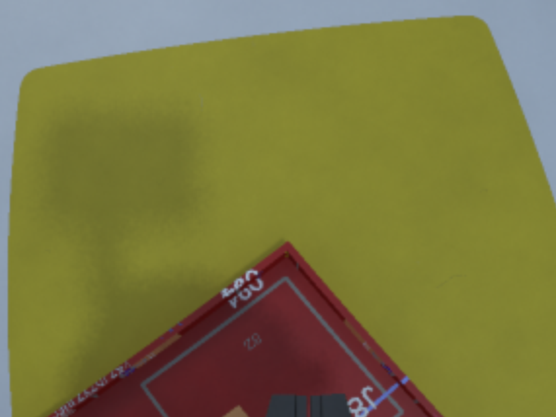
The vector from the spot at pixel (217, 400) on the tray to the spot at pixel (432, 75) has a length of 22.3 cm.
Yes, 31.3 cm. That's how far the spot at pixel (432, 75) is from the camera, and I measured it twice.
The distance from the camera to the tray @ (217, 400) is 24.9 cm.
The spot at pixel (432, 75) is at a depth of 31.3 cm.
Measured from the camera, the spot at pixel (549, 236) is 27.6 cm away.
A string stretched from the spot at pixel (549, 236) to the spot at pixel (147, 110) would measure 23.1 cm.
